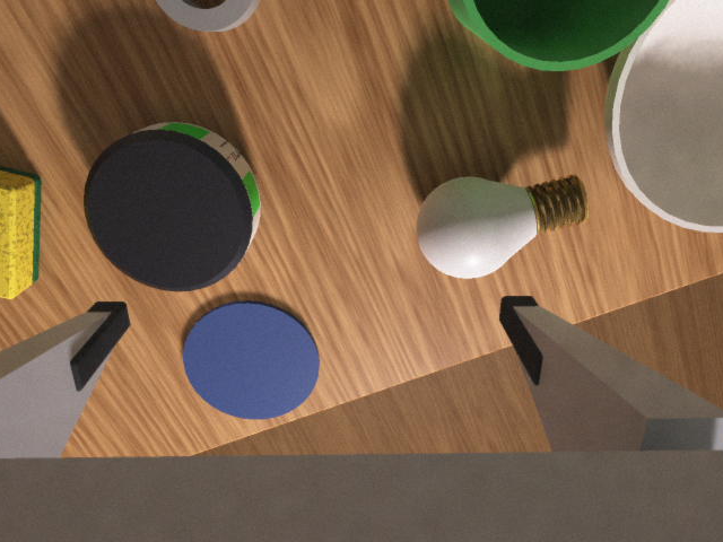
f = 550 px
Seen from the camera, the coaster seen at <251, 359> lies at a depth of 33.8 centimetres.
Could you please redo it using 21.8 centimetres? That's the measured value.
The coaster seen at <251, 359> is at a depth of 21.8 centimetres.
